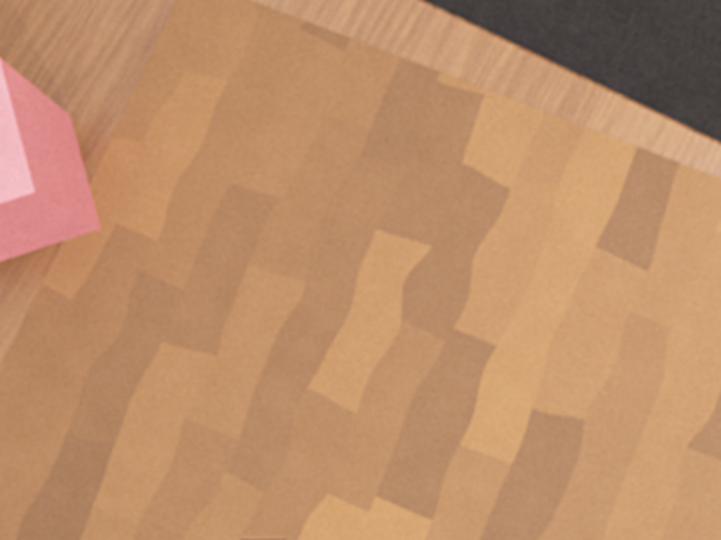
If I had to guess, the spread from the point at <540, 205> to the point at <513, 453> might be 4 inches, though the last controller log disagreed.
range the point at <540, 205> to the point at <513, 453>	3 inches
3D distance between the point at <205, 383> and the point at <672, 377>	6 inches
